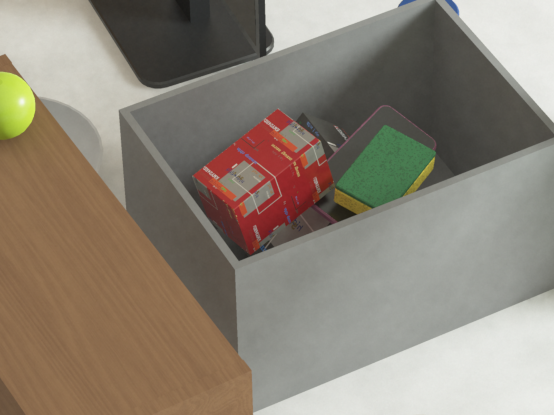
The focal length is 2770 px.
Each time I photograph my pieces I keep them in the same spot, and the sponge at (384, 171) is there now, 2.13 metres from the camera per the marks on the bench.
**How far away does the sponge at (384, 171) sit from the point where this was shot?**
2.13 metres

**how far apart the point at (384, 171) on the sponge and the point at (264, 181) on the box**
0.1 metres

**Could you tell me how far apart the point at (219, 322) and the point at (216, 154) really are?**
0.18 metres

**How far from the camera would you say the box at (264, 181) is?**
2.09 metres

